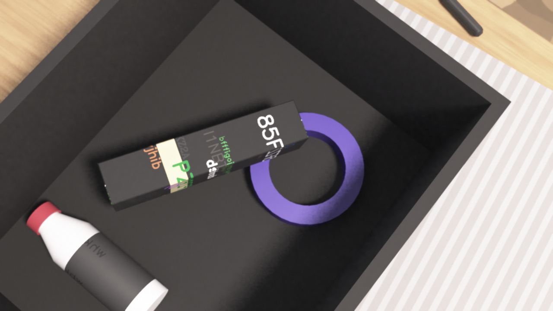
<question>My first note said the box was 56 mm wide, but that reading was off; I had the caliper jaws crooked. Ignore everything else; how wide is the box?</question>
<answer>approximately 47 mm</answer>
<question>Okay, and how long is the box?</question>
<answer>approximately 184 mm</answer>
